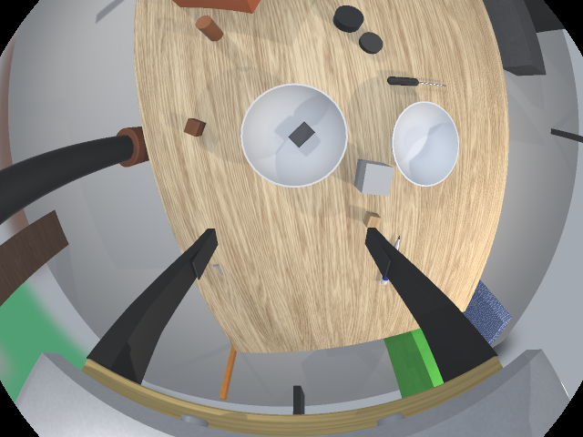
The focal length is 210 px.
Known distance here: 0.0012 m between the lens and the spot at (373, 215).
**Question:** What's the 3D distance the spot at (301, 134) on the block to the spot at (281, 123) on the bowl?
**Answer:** 0.043 m

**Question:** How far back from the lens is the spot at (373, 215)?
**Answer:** I think there's been a mix-up: it looks like 0.392 m, not 0.0012 m.

